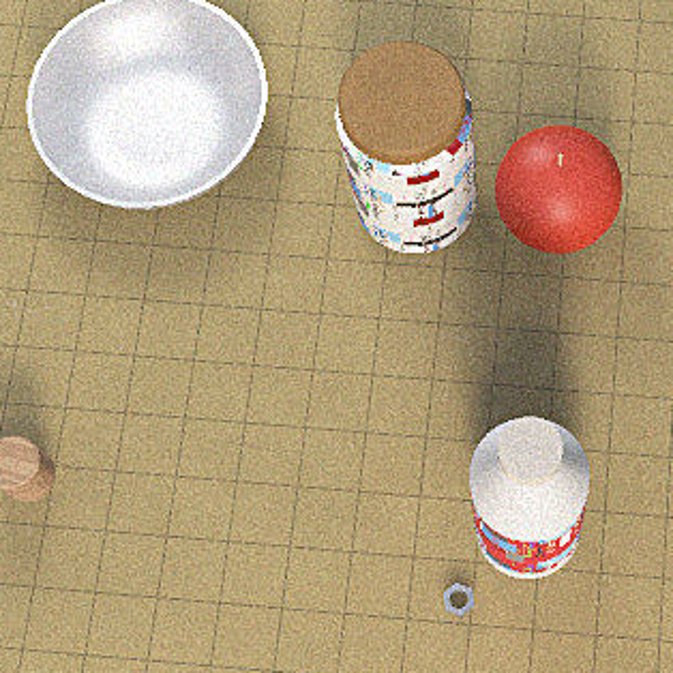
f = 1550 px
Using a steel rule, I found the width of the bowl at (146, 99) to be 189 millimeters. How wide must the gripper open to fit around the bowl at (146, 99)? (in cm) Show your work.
Physical size = 18.9 cm (your figure)
No estimate is needed, so the answer is 18.9 cm.
